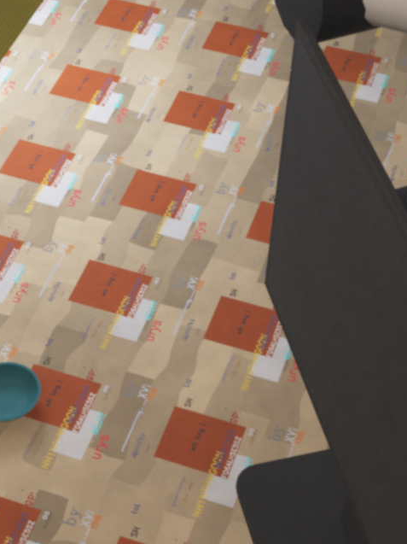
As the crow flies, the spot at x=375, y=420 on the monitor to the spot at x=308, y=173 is 225 millimeters.
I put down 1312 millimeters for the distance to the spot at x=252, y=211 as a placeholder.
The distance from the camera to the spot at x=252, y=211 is 1422 millimeters.
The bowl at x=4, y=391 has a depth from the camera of 1222 millimeters.
